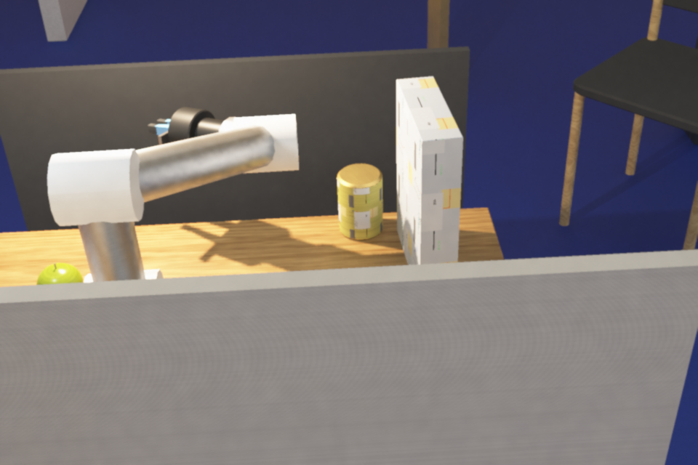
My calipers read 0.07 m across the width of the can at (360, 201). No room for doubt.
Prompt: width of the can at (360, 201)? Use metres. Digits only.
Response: 0.07

